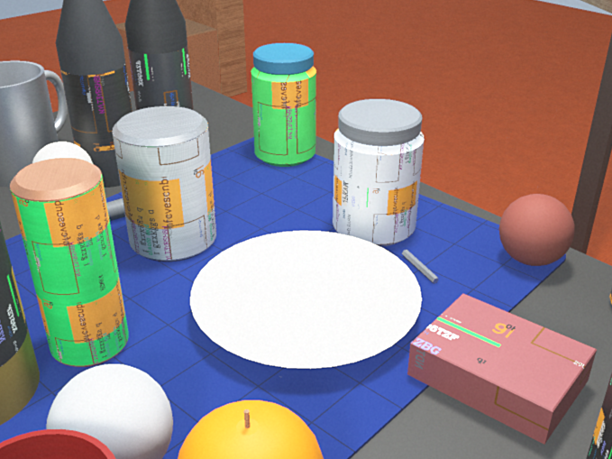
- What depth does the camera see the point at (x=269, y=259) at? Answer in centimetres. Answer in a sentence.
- Relative to the camera, the point at (x=269, y=259) sits at a depth of 57 cm.
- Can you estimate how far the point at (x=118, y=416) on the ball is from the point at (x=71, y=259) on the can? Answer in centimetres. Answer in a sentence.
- Taking depth into account, the point at (x=71, y=259) on the can and the point at (x=118, y=416) on the ball are 11 cm apart.
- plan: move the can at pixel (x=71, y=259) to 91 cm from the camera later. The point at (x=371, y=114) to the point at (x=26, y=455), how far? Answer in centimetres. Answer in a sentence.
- As the crow flies, the point at (x=371, y=114) to the point at (x=26, y=455) is 36 cm.
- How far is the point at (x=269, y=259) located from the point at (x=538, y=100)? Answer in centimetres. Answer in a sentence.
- The distance from the point at (x=269, y=259) to the point at (x=538, y=100) is 313 cm.
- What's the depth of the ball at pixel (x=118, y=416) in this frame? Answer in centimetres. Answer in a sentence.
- The ball at pixel (x=118, y=416) sits 36 cm from the camera.
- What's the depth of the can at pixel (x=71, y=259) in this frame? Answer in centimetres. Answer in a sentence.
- The range from the camera to the can at pixel (x=71, y=259) is 43 cm.
